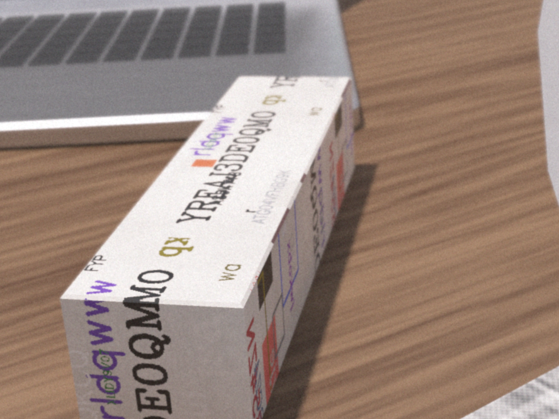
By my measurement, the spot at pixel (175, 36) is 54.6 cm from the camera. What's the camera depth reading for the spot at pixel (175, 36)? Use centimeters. 54.6
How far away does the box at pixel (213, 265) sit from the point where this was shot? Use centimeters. 24.3
